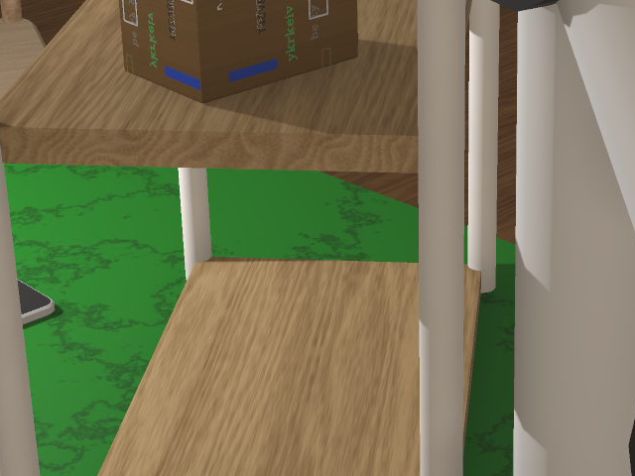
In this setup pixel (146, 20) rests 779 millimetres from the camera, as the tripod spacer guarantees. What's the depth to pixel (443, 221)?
725 millimetres

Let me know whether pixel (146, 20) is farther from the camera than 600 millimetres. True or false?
True

